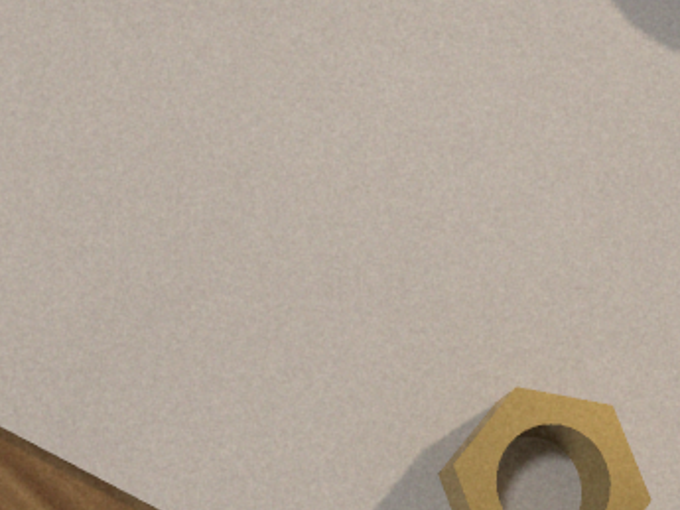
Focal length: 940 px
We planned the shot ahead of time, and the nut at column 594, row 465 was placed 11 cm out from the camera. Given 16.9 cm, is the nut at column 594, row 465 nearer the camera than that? yes
